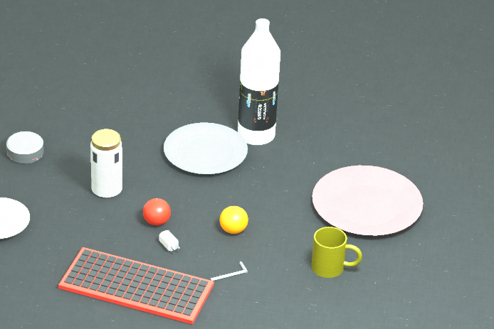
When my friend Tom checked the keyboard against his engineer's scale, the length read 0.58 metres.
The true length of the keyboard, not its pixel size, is 0.58 metres.
